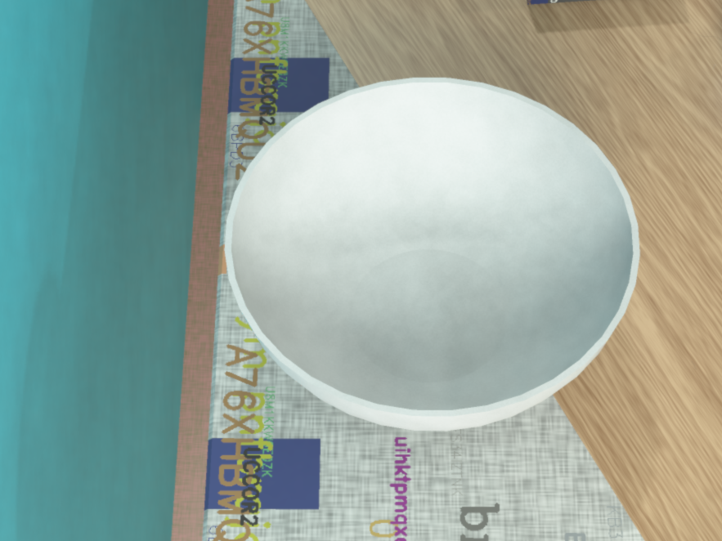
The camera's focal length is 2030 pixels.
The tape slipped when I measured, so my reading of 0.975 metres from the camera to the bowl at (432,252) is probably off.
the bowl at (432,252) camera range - 0.99 metres
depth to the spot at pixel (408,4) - 1.086 metres
